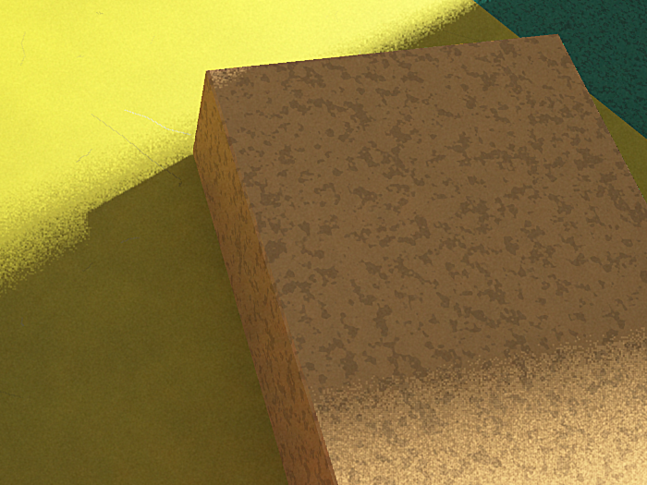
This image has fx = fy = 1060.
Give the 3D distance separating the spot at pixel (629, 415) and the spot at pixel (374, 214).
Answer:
9.2 centimeters.
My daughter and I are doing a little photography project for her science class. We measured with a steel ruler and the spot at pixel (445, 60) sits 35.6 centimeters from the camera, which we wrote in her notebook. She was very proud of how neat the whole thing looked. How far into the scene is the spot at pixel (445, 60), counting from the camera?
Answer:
35.6 centimeters.
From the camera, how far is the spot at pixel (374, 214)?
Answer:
31.7 centimeters.
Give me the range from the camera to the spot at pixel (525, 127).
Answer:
34.7 centimeters.
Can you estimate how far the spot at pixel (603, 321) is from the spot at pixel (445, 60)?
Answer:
10.3 centimeters.
